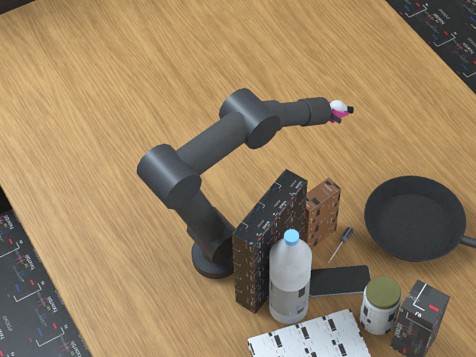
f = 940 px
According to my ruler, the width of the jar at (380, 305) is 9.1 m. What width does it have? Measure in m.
That 9.1 m doesn't fit this picture. I'd estimate 0.08 m.
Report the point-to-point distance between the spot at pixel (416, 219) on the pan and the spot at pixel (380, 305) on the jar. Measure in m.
0.35 m
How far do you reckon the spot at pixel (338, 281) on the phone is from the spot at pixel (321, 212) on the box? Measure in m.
0.17 m
